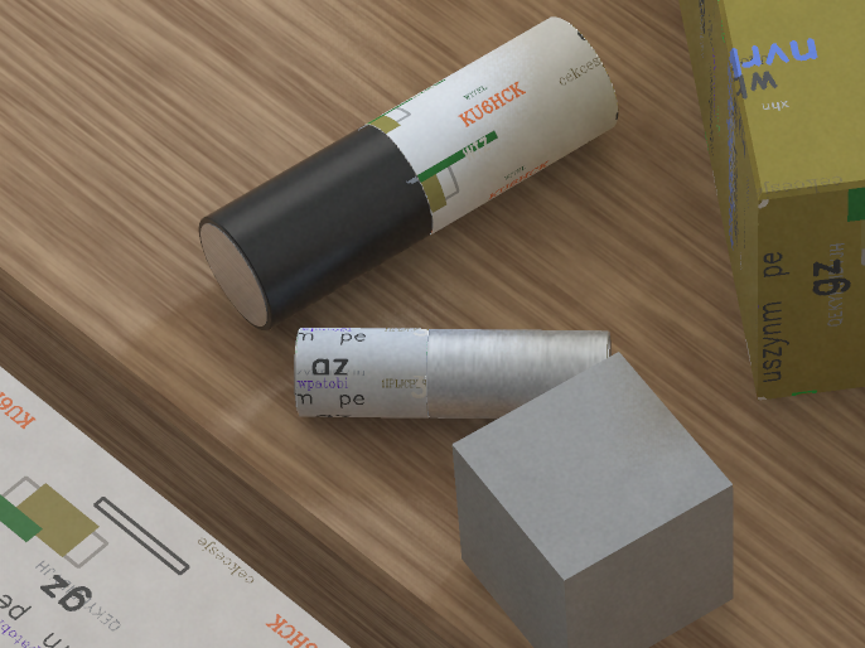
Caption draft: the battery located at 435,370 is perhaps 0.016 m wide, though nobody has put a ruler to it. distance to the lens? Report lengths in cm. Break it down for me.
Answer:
Actual size ≈ 1.4 cm
Opposite edges: (452, 330), (452, 418)
Size in the image = 418 - 330 = 88 px
Focal length ≈ 4990 px
Depth = focal length · actual size / size in the image = 4990 · 1.4 / 88 = 79.4 cm
